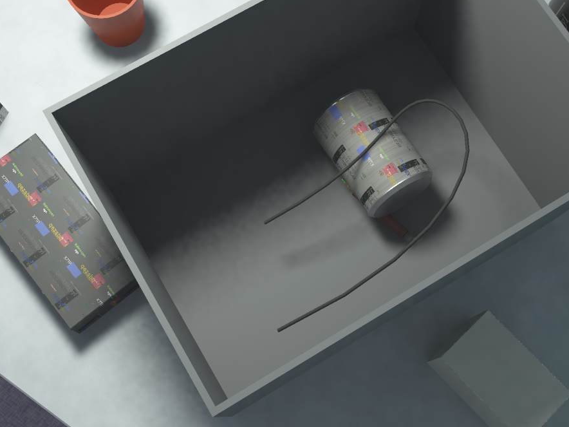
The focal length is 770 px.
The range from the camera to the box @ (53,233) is 74 centimetres.
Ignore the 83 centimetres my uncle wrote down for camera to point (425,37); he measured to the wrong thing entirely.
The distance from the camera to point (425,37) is 82.4 centimetres.
